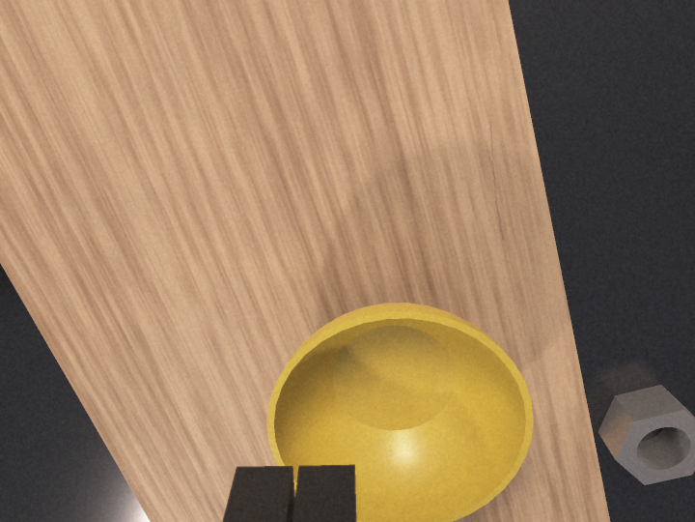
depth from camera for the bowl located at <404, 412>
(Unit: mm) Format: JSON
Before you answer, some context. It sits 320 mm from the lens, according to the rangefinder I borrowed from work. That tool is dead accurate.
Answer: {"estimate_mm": 320}
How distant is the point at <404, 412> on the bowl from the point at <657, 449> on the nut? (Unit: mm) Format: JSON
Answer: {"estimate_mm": 151}
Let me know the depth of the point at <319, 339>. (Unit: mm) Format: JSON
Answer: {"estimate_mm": 253}
